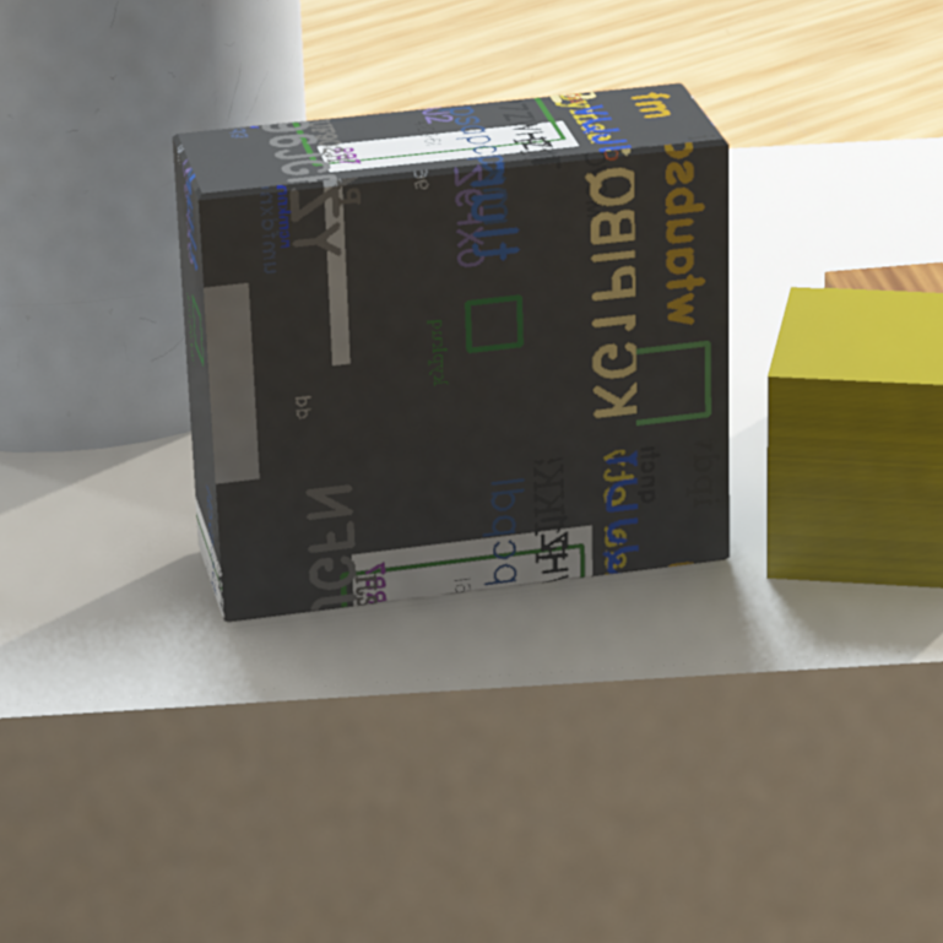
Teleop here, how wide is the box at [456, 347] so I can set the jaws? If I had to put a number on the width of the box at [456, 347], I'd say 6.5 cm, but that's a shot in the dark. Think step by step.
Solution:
Depth: about 64.2 cm
Edge pixels: (187, 379), (729, 324)
Size in pixels = sqrt((729 - 187)^2 + (379 - 324)^2) = 545 px
Focal length: about 3960 px
True size = depth * size in pixels / focal length = 64.2 * 545 / 3960 = 8.8 cm
